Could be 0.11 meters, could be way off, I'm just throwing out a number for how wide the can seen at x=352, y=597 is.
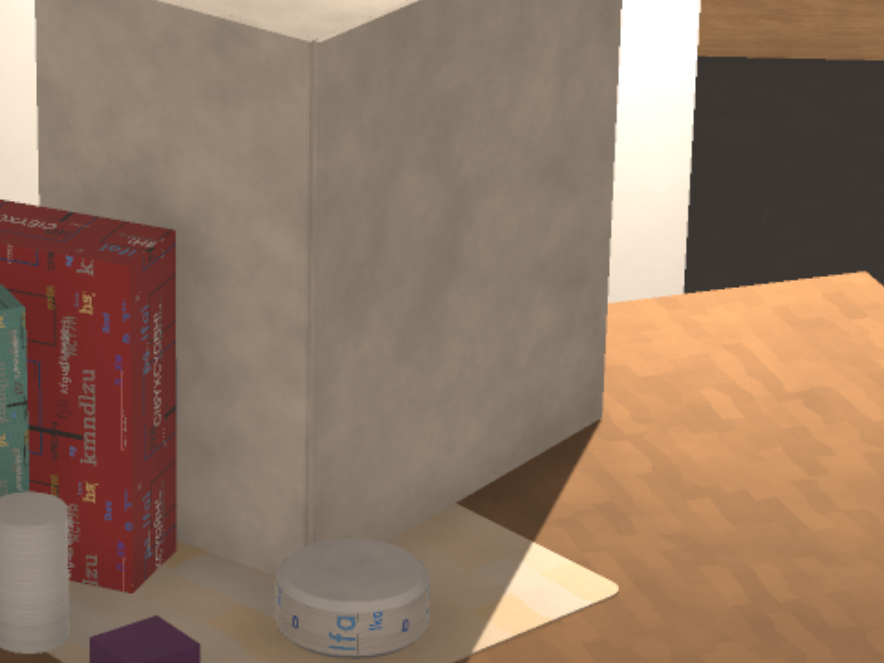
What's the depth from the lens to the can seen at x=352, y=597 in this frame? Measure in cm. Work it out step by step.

True span ≈ 8.3 cm
Edges: (277, 598), (429, 598)
Span in pixels = 429 - 277 = 152 px
Focal length ≈ 4010 px
Distance = focal length × true span / span in pixels = 4010 × 8.3 / 152 = 219.0 cm
